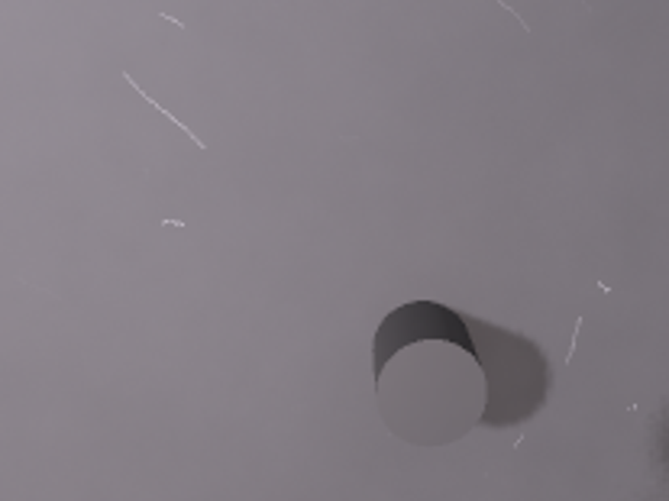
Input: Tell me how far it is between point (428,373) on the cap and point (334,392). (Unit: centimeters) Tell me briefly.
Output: About 3.5 centimeters, straight-line.
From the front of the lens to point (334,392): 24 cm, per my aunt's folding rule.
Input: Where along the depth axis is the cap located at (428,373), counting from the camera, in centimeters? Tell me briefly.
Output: 21 centimeters.
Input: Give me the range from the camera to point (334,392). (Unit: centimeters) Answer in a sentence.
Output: The stated value is 24 centimeters.
